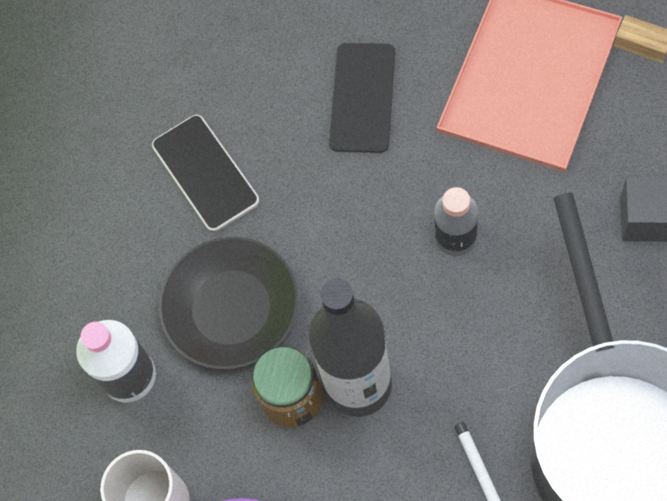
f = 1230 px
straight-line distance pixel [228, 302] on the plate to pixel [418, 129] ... 1.1 feet
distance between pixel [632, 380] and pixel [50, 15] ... 2.9 feet
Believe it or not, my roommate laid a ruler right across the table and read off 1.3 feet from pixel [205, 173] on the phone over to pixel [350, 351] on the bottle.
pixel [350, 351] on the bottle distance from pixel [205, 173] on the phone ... 1.3 feet
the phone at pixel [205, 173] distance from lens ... 4.8 feet
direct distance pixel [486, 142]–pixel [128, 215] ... 1.4 feet
